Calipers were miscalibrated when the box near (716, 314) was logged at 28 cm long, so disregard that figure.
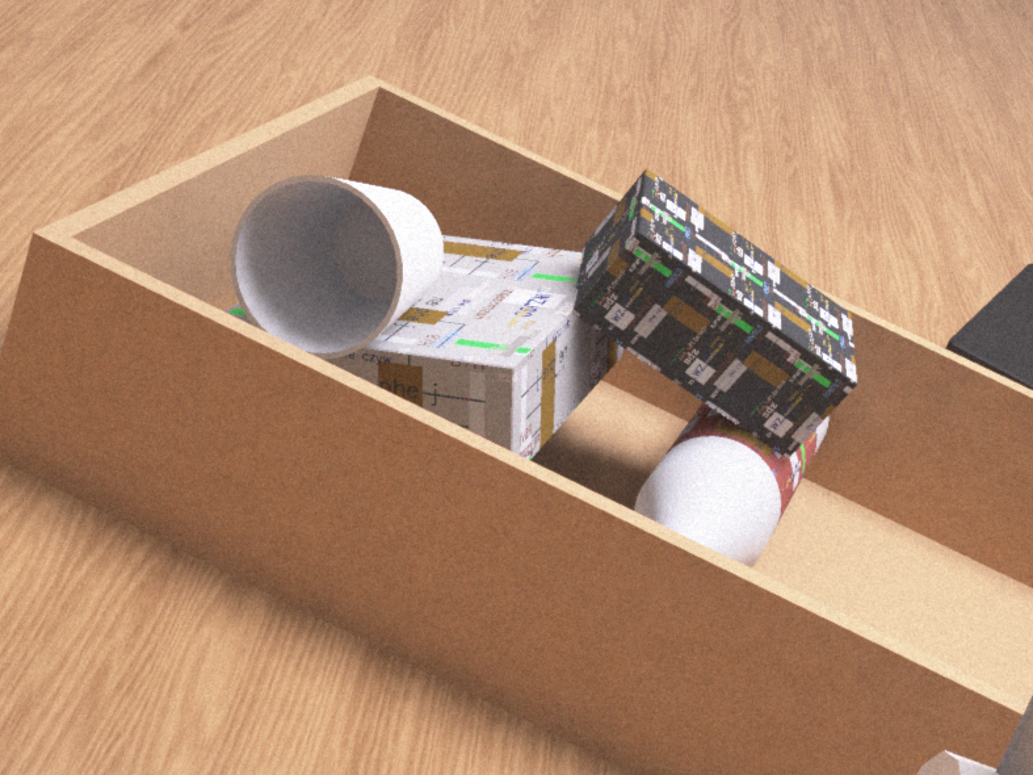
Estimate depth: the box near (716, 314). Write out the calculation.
Physical size ~ 16.8 cm
Edge pixels: (595, 231), (839, 403)
Size in the image = sqrt((839 - 595)**2 + (403 - 231)**2) = 299 px
Focal length ~ 2020 px
Distance = focal length * physical size / size in the image = 2020 * 16.8 / 299 = 113.5 cm
